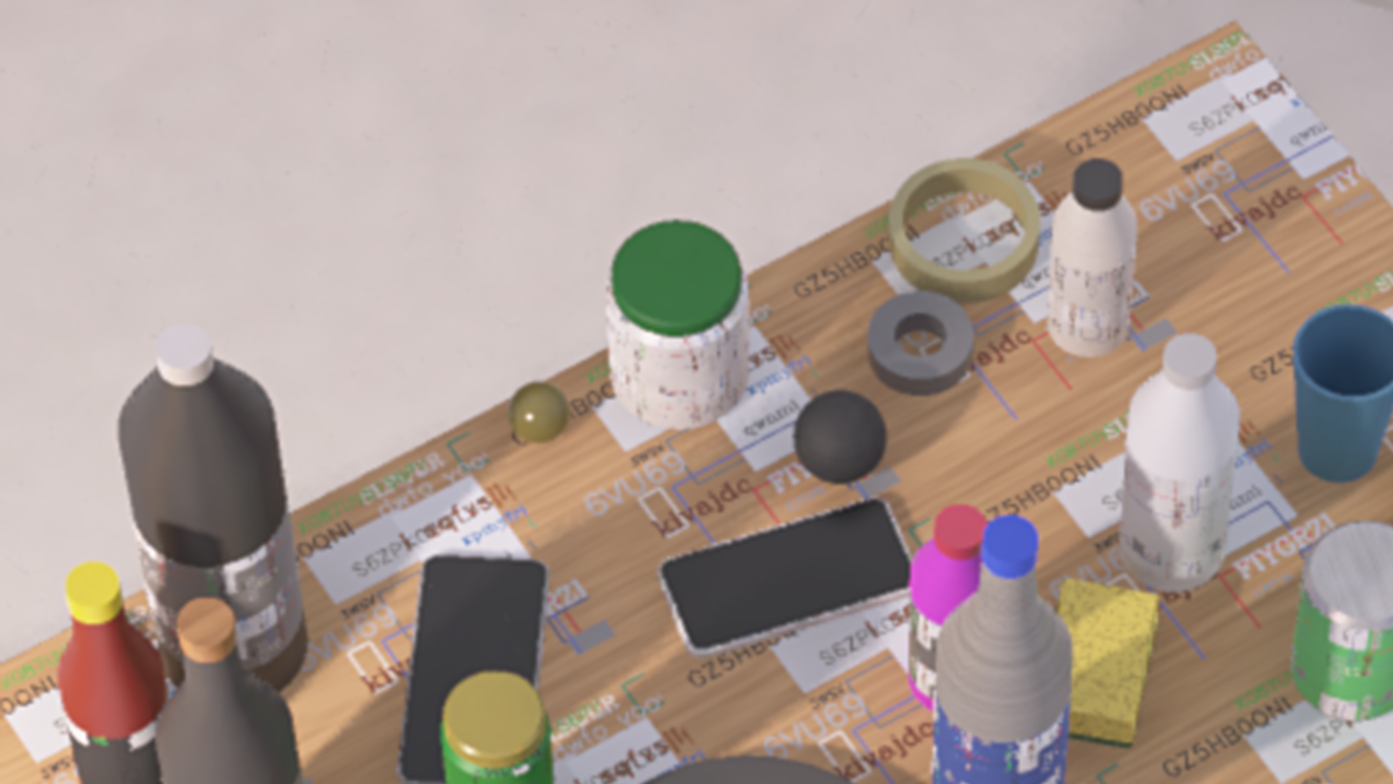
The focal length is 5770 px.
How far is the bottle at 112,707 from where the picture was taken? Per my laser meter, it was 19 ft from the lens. 19 ft
